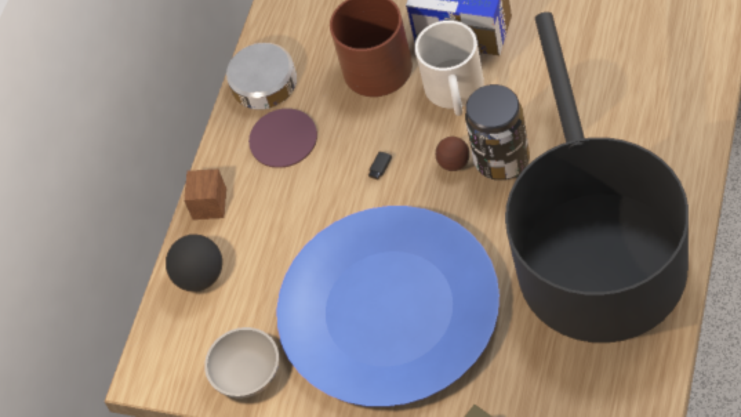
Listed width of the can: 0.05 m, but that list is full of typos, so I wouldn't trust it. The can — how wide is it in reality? 0.08 m
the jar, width 0.07 m
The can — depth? 2.26 m
